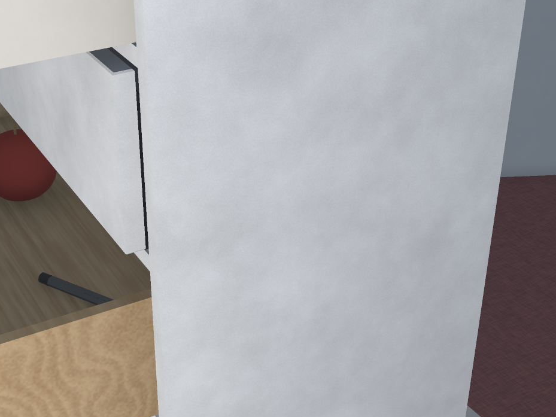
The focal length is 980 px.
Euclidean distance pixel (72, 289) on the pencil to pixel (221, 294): 0.18 meters
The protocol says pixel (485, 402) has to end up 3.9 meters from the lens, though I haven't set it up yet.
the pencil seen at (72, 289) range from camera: 0.7 meters
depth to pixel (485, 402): 2 meters
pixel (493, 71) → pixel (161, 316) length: 0.25 meters
